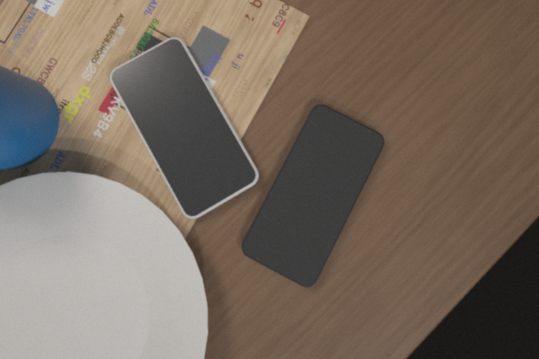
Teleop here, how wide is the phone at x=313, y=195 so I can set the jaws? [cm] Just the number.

7.1

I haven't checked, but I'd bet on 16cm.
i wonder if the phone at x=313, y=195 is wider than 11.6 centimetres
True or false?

false

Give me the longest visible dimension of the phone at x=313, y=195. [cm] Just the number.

14.7

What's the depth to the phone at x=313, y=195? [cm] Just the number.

43.6

